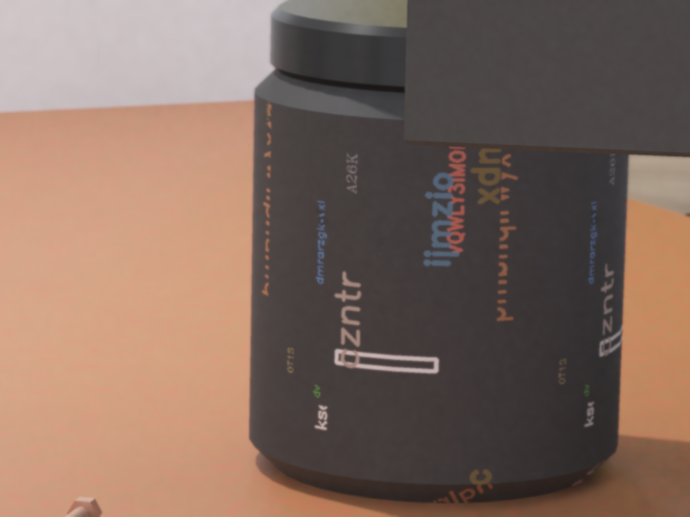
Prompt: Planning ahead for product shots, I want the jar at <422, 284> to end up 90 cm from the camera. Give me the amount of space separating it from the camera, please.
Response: Approximately 74.2 cm

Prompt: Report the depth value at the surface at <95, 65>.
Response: Approximately 136.2 cm

